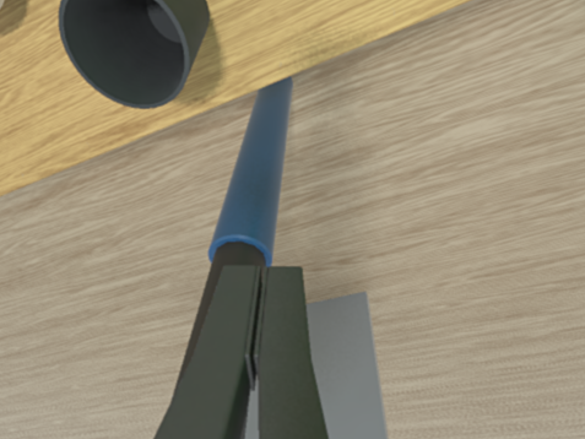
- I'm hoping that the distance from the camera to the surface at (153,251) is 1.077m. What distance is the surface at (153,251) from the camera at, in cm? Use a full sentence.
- Relative to the camera, the surface at (153,251) sits at a depth of 146.6 centimetres.
